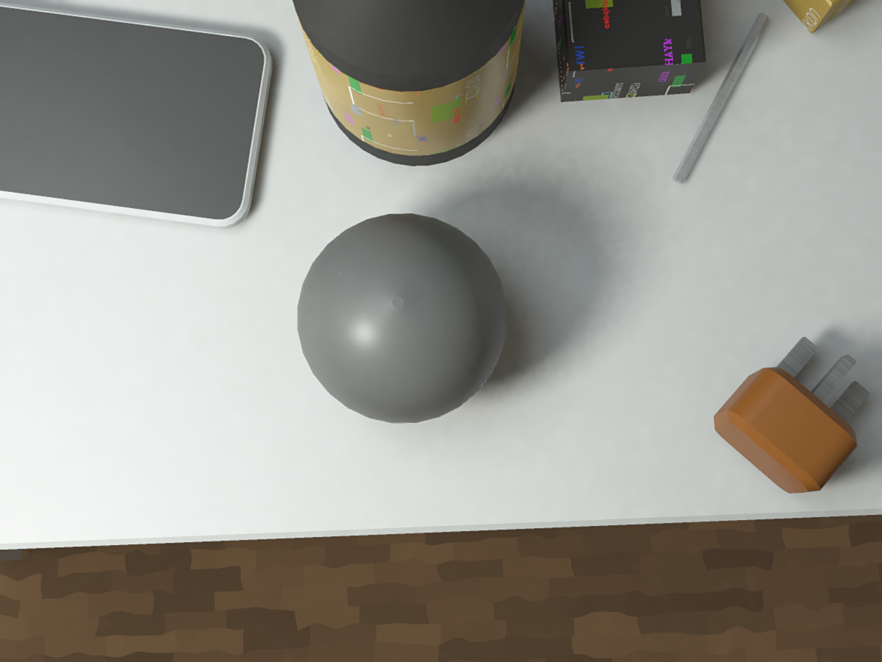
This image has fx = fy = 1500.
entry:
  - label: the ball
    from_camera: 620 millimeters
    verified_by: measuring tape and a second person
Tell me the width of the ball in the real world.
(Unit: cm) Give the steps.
Distance ≈ 62.0 cm, as given
Edges: (298, 318), (506, 318)
Apparent size = 506 - 298 = 208 px
Real size = distance · apparent size / focal length = 62.0 · 208 / 1500 = 8.6 cm
